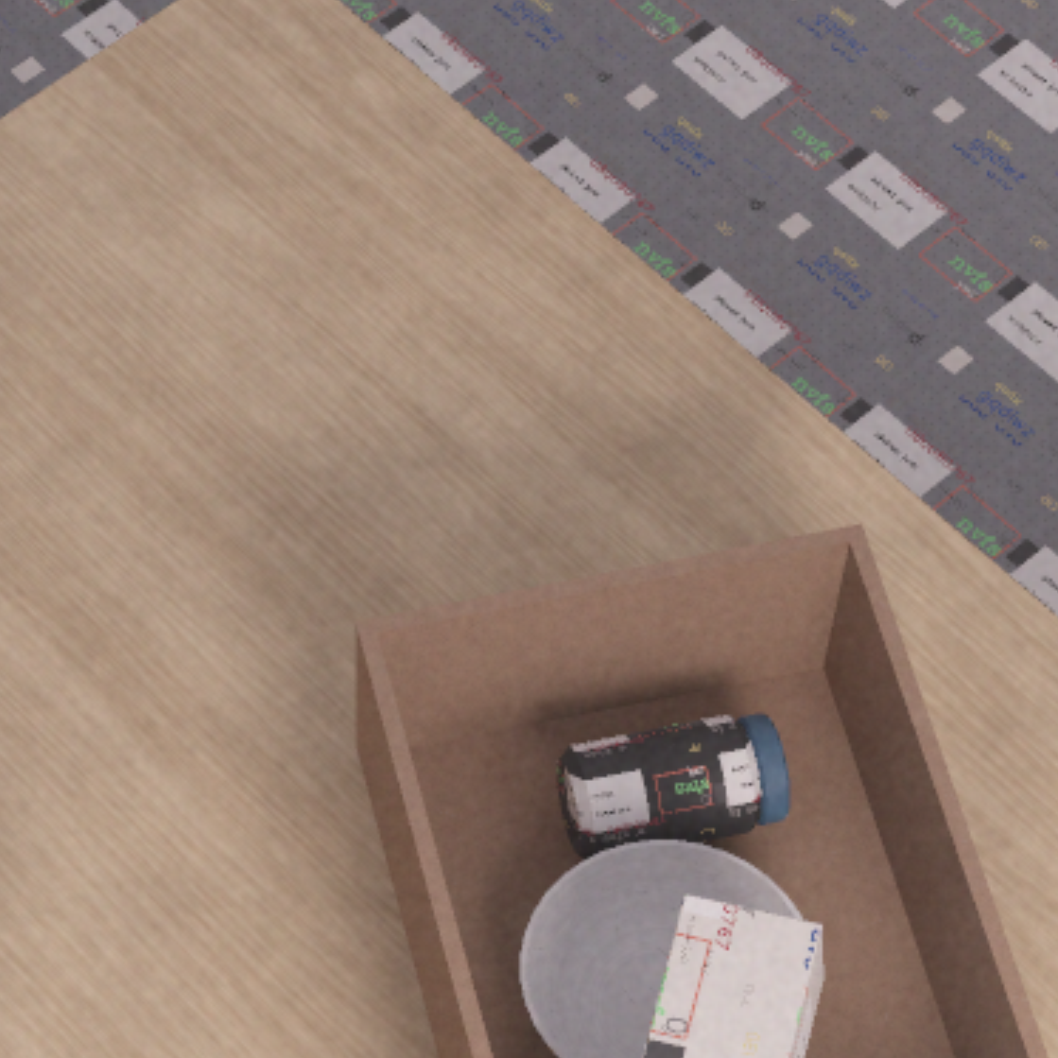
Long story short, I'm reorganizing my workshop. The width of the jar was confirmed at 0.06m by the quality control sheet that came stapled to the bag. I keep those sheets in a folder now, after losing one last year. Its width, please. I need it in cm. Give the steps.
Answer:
True size ≈ 6.0 cm (your figure)
There's nothing to calculate: the width is 6.0 cm.
